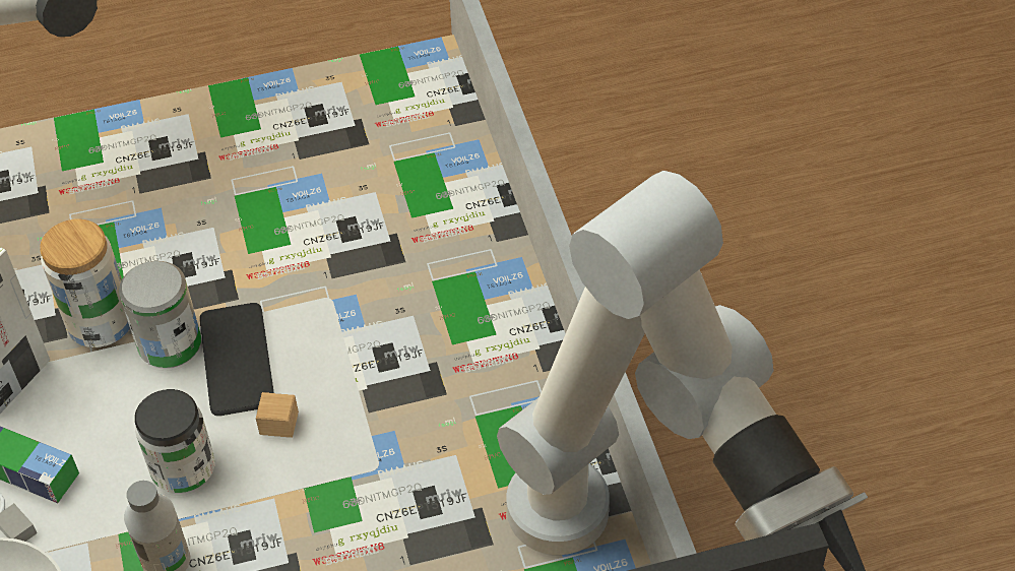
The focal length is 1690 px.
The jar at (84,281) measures 0.08 m across.
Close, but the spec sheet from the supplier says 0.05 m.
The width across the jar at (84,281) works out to 0.05 m.
